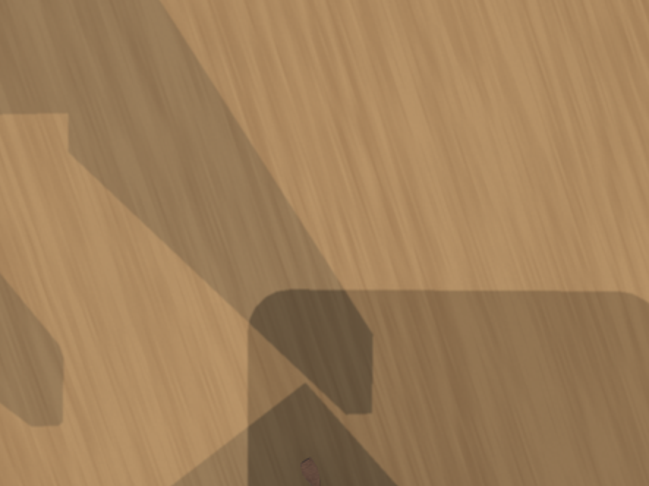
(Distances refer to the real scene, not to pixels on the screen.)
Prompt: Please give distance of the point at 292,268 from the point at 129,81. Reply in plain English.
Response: Somewhere around 5.3 centimetres.

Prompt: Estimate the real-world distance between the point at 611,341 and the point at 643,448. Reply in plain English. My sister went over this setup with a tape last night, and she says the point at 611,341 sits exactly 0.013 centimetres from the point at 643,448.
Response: I think there's been a mix-up: it looks like 2.5 centimetres, not 0.013 centimetres.

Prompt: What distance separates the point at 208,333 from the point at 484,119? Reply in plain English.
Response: 7.6 centimetres

